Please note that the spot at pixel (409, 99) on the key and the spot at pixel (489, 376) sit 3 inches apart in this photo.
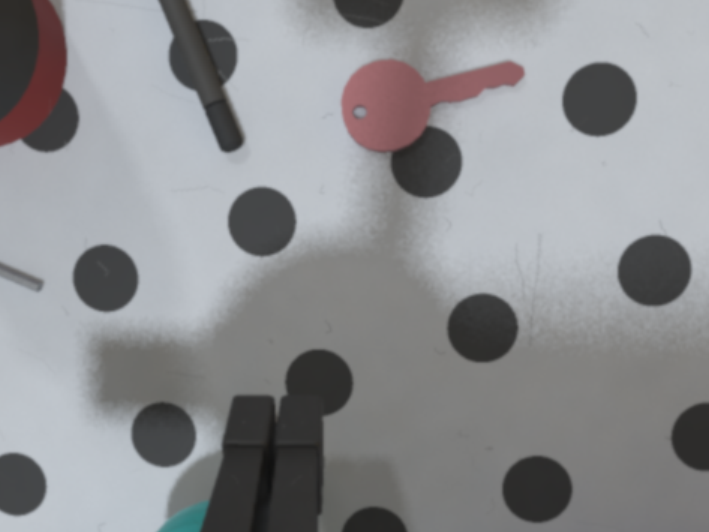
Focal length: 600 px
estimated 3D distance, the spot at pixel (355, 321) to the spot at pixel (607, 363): 3 inches
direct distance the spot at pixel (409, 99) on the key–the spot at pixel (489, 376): 3 inches
